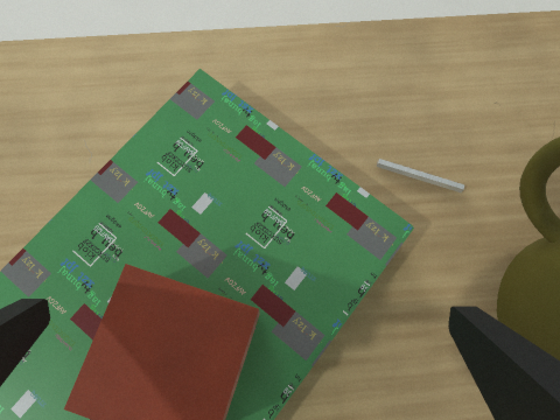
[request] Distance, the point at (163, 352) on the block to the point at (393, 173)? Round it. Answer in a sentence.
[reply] They're about 15 centimeters apart.
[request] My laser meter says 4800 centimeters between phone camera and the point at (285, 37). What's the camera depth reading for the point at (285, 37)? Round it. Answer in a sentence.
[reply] That 4800 centimeters doesn't fit this picture. I'd estimate 24 centimeters.
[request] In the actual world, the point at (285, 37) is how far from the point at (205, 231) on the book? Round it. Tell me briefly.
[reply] Looks like 13 centimeters.
